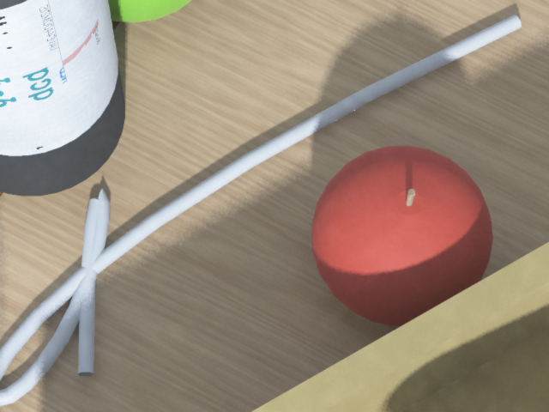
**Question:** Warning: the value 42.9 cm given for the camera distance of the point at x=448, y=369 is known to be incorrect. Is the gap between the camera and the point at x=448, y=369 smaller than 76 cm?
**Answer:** Yes

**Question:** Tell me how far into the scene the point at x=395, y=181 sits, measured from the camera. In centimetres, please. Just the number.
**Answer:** 58.4

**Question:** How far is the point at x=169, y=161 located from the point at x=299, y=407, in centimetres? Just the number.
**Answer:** 15.5

